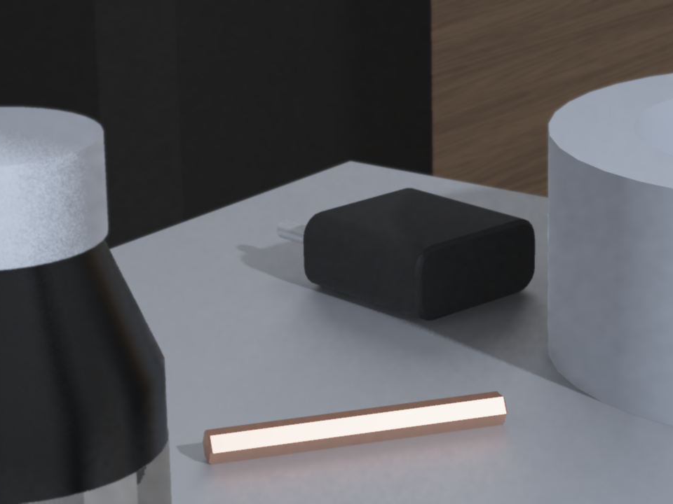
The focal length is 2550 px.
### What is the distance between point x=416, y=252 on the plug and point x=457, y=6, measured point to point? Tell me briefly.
Estimated: 404.4 centimeters.

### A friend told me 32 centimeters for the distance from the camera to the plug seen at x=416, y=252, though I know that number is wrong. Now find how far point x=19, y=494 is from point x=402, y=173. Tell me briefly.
37 centimeters

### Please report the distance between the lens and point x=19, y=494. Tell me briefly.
About 31.3 centimeters from the camera.

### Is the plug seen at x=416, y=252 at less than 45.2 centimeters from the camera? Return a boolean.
False

